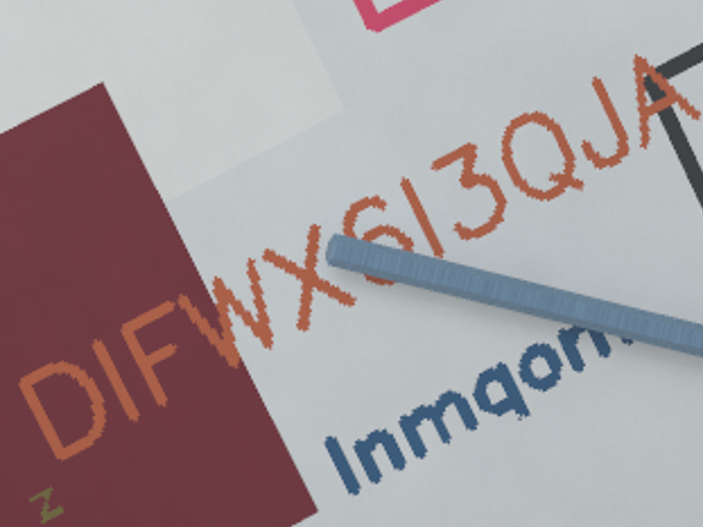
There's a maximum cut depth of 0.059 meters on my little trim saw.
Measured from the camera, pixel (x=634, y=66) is 0.334 meters away.
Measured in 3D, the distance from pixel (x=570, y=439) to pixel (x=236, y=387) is 0.064 meters.
